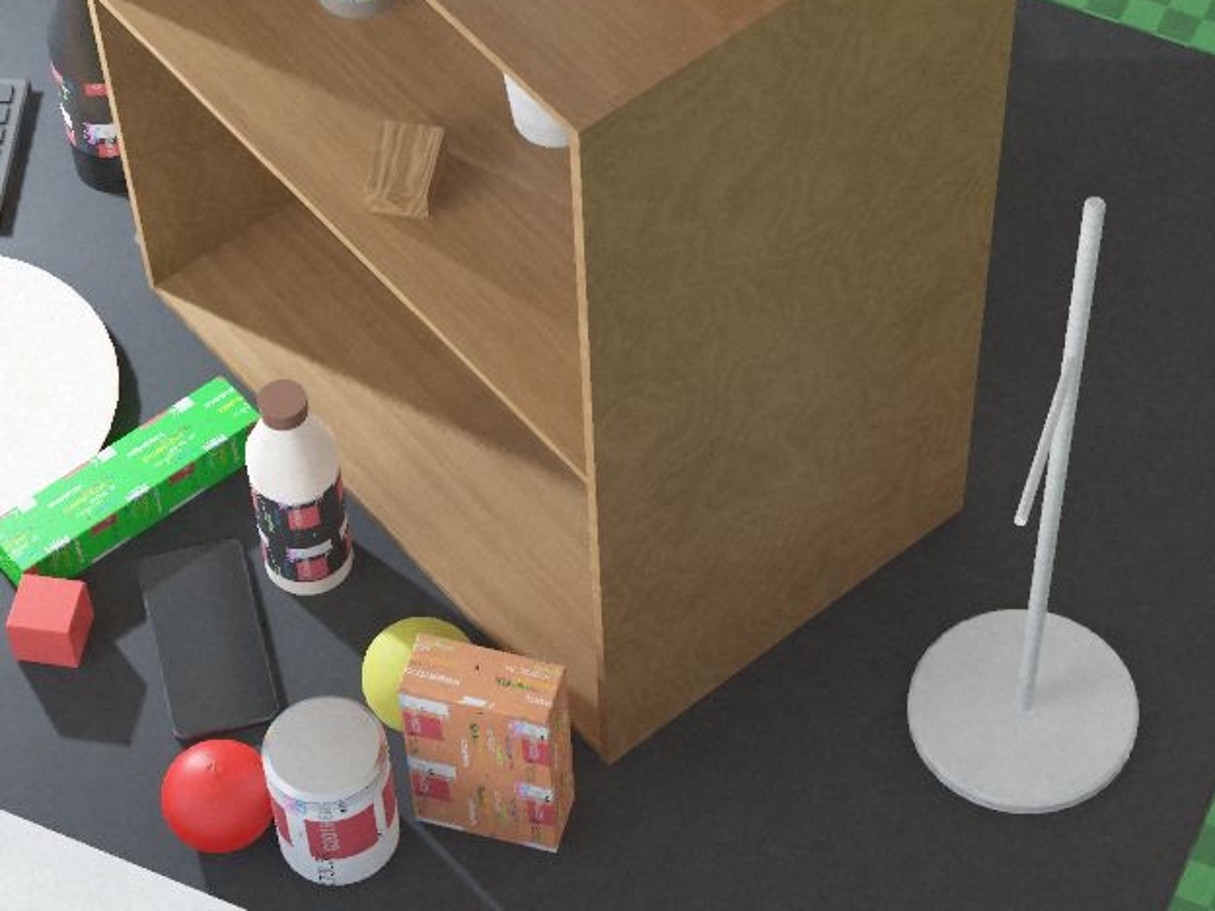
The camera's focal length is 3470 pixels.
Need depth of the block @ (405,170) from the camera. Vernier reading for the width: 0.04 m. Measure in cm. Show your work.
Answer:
Physical size = 4.0 cm (as stated)
Edge pixels: (372, 161), (438, 177)
Size in pixels = sqrt((438 - 372)^2 + (177 - 161)^2) = 68 px
Distance from the camera = focal length * physical size / size in pixels = 3470 * 4.0 / 68 = 204.1 cm
